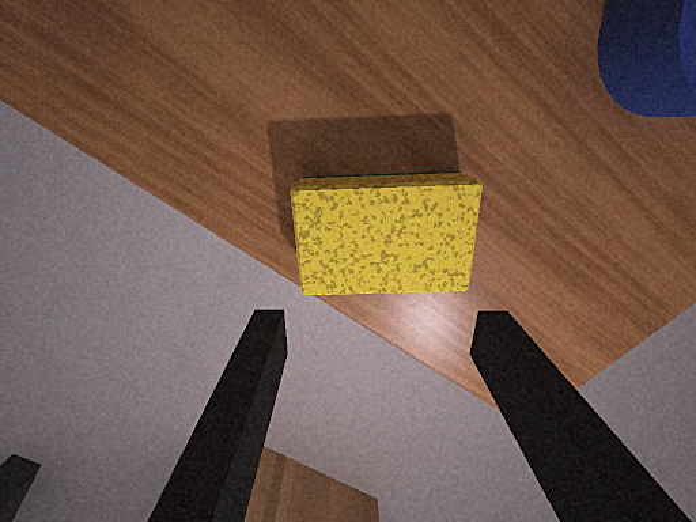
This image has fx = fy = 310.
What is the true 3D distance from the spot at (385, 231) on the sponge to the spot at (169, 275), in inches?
41.8
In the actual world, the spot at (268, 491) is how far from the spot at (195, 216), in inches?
55.6
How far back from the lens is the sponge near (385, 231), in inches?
7.1
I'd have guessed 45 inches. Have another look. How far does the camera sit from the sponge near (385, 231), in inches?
7.1
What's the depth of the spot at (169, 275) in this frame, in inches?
41
